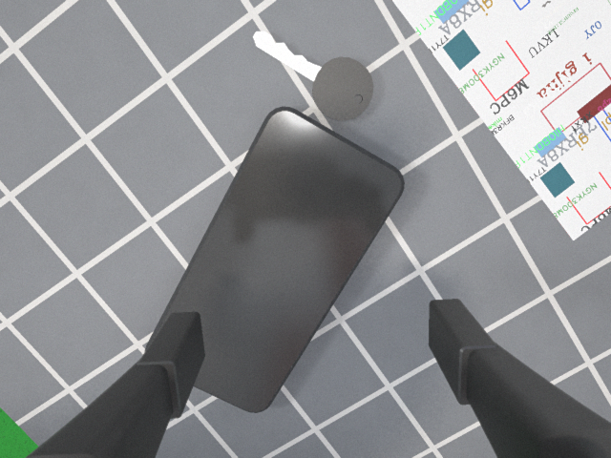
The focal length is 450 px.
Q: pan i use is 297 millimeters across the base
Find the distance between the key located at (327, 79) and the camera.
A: Estimated at 201 millimeters.
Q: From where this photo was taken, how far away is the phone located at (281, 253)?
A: Around 216 millimeters.
